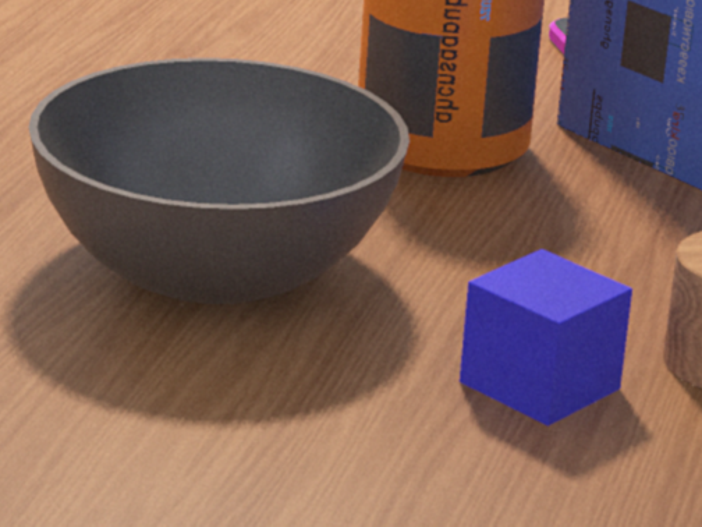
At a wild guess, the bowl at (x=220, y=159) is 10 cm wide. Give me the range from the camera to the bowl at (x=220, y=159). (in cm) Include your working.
Real size ~ 12.4 cm
Opposite edges: (41, 180), (397, 180)
Apparent size = 397 - 41 = 356 px
Focal length ~ 2360 px
Depth = focal length * real size / apparent size = 2360 * 12.4 / 356 = 82.2 cm
